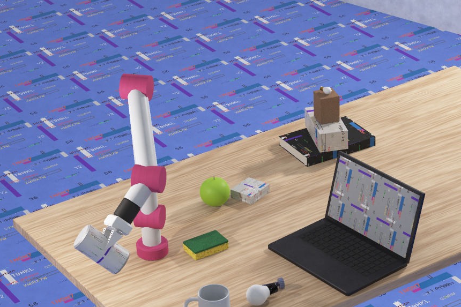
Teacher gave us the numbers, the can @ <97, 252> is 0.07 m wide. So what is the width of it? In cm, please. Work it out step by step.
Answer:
Physical size: about 7.0 cm (as stated)
So the width is 7.0 cm.
